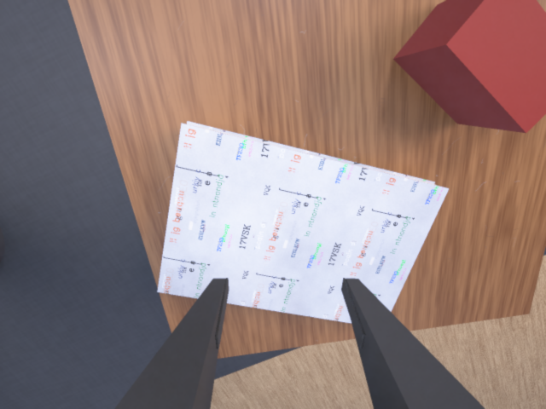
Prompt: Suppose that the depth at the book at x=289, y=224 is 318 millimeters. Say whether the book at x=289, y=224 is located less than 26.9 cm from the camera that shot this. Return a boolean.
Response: false

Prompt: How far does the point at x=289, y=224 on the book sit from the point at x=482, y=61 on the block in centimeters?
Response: approximately 21.4 cm

